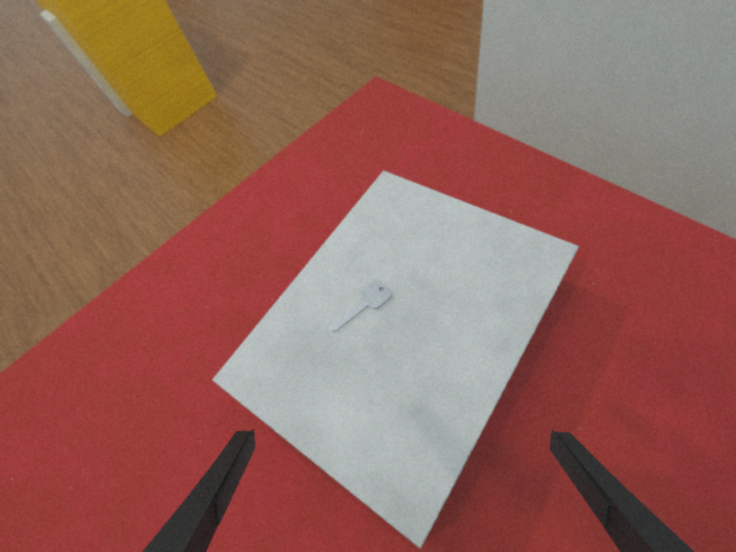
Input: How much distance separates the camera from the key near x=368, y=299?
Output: 12 inches.
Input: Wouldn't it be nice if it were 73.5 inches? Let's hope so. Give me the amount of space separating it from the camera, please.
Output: 12 inches.
